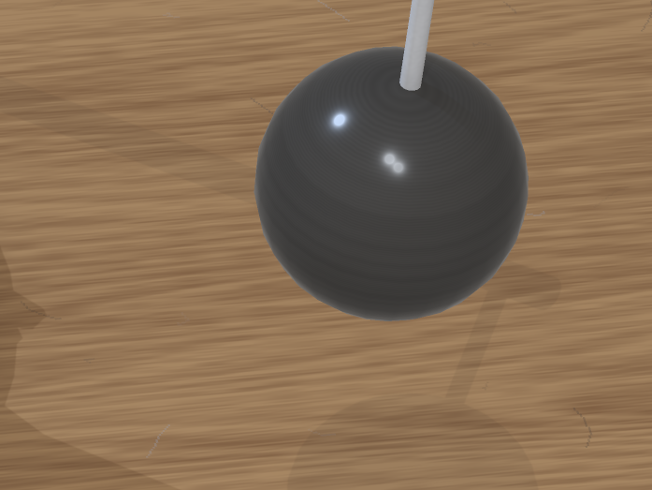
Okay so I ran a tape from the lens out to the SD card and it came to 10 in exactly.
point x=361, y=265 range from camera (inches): 26
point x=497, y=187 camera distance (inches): 26
